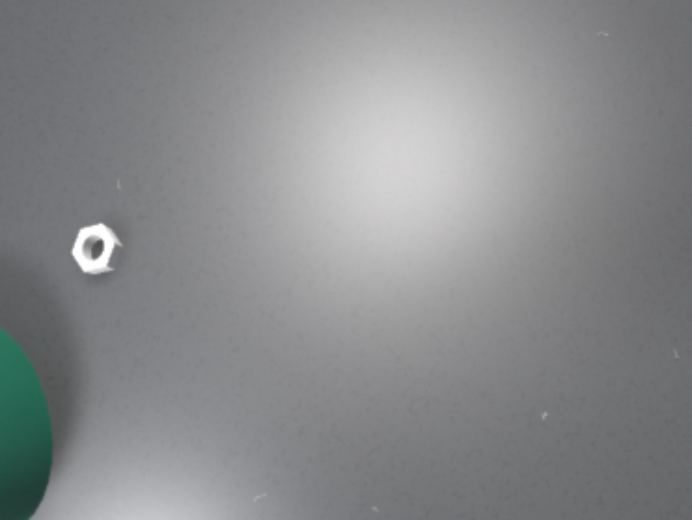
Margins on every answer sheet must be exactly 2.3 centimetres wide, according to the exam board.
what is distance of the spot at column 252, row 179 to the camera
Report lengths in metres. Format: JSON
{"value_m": 0.24}
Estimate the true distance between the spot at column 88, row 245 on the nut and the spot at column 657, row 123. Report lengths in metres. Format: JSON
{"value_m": 0.296}
